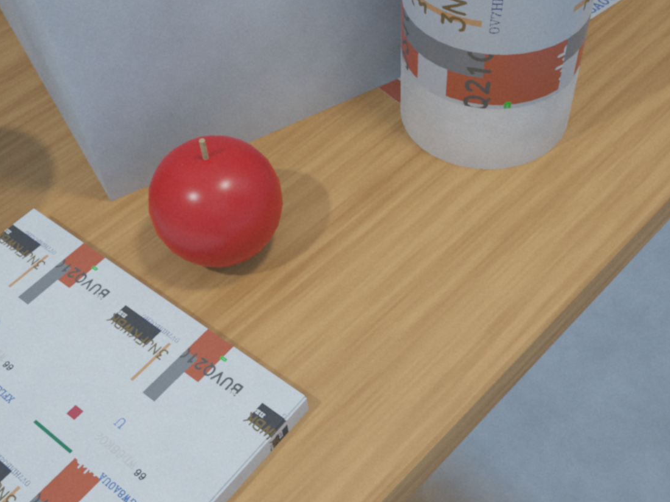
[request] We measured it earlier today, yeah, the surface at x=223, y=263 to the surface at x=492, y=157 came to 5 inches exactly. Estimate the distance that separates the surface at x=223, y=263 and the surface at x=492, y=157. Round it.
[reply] I'll go with the given 5 inches.
